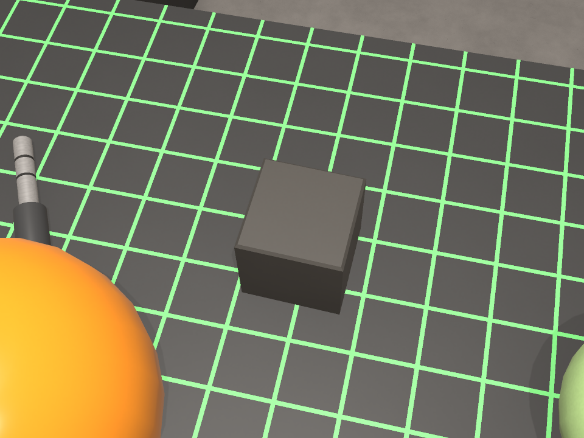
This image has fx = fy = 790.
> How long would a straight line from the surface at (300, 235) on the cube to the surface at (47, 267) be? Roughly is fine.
7 cm
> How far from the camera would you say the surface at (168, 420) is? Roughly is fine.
23 cm
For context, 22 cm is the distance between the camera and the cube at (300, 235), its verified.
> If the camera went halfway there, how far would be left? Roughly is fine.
11 cm
